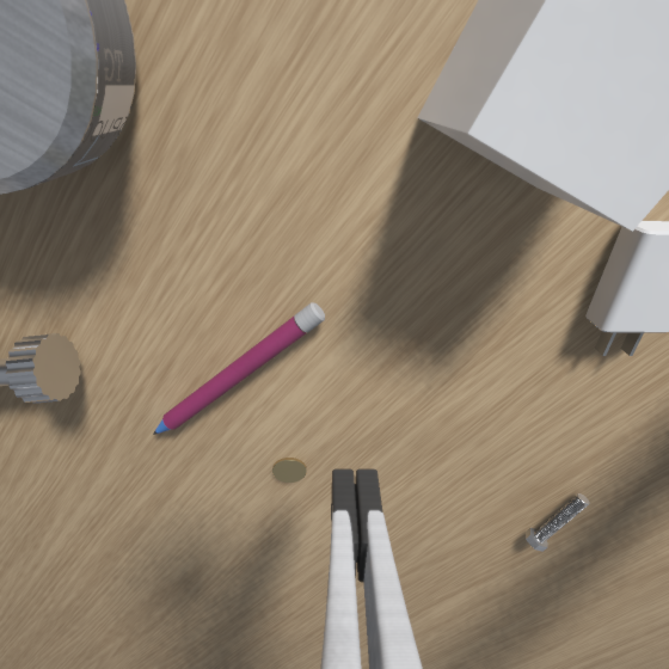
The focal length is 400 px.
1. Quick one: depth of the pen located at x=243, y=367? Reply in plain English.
In camera coordinates, the pen located at x=243, y=367 has a depth of 181 millimeters.
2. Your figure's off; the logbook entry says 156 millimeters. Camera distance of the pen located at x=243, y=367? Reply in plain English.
The camera sees the pen located at x=243, y=367 at a depth of 156 millimeters.
